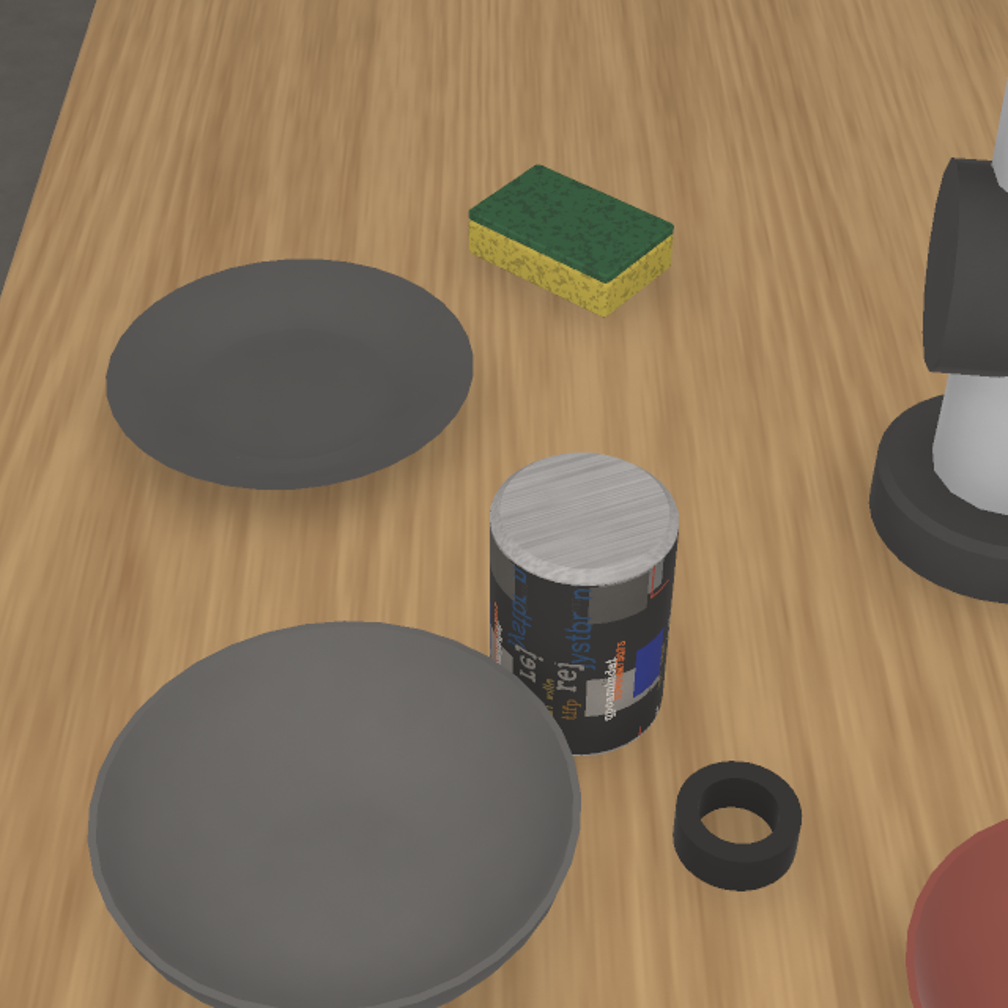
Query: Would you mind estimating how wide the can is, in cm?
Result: 7.1
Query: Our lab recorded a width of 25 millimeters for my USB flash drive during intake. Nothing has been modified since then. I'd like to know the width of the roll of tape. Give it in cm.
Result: 4.9
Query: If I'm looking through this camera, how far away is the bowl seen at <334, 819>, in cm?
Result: 73
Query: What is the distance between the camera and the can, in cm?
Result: 68.8
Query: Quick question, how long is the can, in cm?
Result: 12.6
